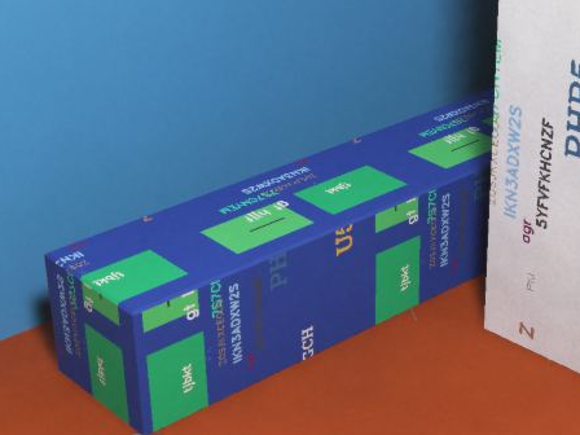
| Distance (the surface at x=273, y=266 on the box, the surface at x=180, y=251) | 1 inch |
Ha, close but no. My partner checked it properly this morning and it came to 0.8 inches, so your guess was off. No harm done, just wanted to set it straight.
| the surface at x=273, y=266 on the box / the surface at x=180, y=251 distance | 0.8 inches |
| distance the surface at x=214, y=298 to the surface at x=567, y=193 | 3.1 inches |
